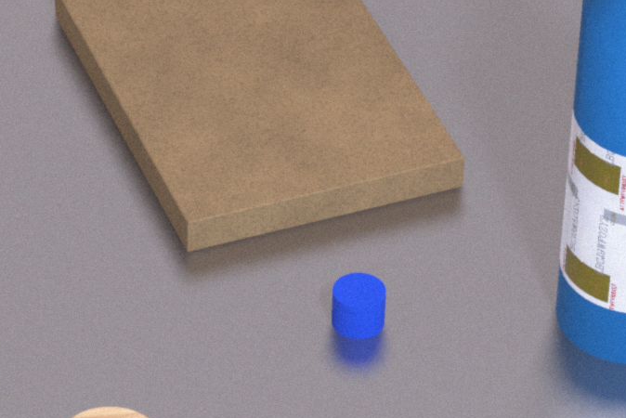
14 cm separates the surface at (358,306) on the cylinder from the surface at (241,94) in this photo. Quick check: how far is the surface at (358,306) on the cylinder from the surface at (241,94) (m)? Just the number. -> 0.14
